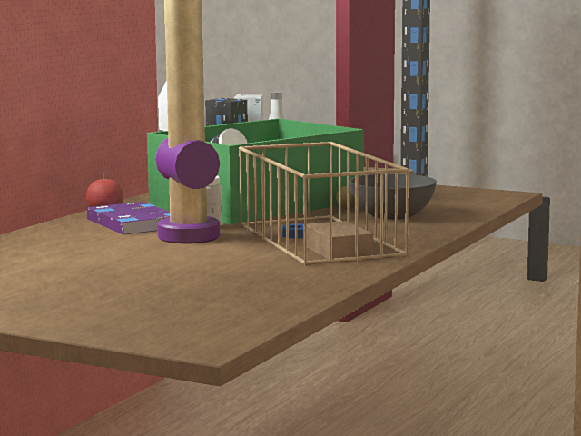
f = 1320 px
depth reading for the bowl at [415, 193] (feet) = 9.3
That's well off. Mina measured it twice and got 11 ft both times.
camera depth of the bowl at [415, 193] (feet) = 11
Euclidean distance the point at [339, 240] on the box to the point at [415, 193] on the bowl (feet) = 1.5
